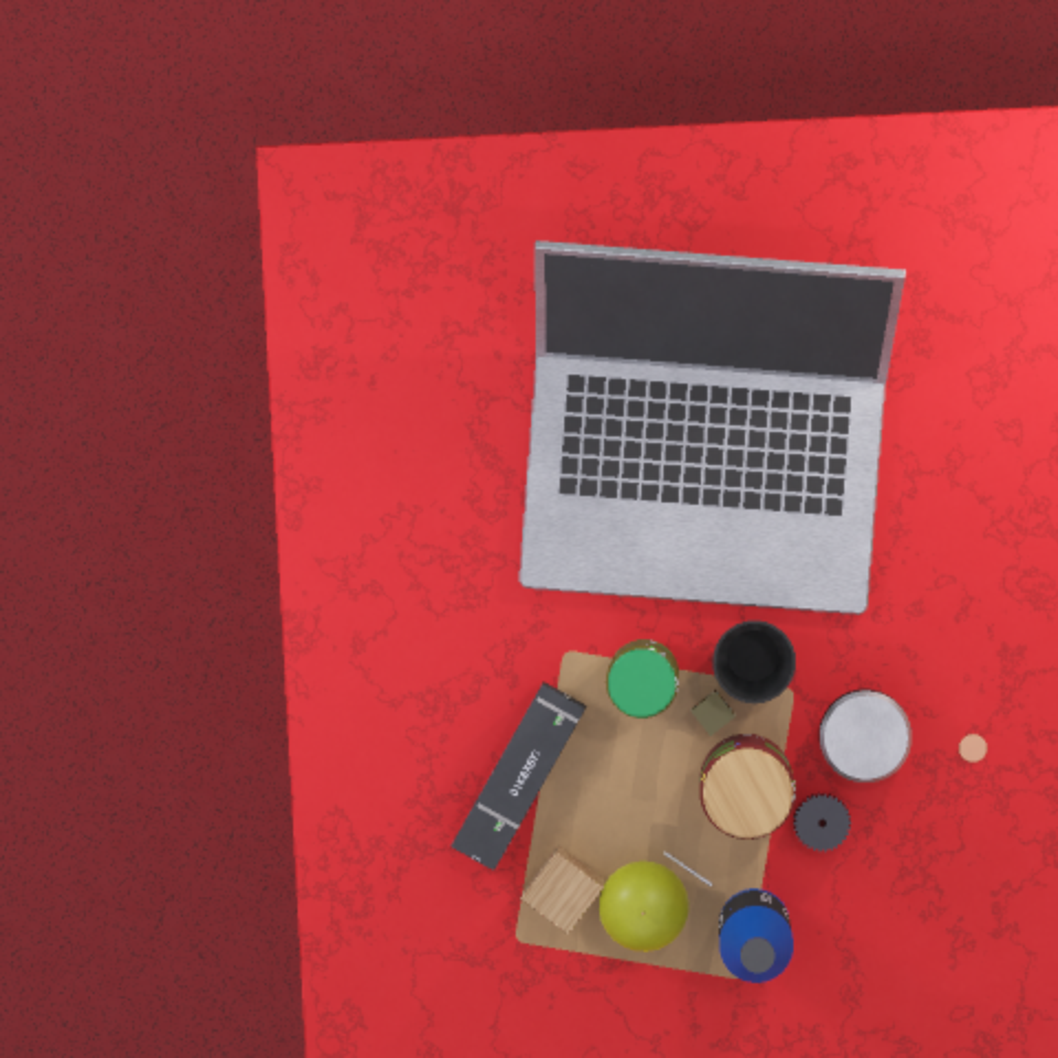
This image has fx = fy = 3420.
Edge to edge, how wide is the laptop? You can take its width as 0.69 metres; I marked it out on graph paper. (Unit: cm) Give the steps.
Actual size ~ 69.0 cm (given)
No estimate is needed, so the answer is 69.0 cm.
